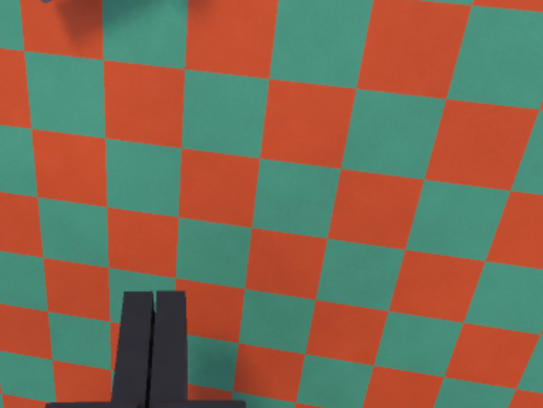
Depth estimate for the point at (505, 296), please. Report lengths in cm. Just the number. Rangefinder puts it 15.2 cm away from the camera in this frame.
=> 15.2
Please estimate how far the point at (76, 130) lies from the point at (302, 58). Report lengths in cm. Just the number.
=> 5.3
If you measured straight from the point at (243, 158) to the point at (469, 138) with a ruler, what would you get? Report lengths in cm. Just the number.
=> 4.7
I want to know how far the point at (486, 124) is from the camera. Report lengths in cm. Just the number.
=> 13.4
